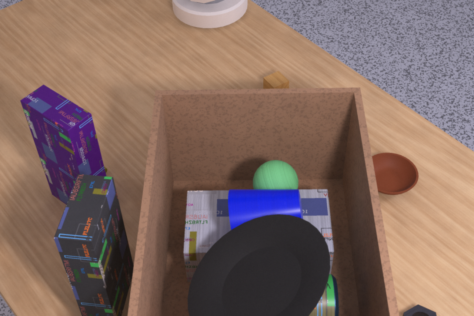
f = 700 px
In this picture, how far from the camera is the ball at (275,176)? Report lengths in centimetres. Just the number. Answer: 85
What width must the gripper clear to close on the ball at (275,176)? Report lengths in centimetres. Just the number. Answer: 5.2
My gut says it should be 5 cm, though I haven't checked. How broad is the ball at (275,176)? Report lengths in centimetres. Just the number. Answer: 5.2
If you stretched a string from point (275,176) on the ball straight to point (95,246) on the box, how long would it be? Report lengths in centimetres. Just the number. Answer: 23.6
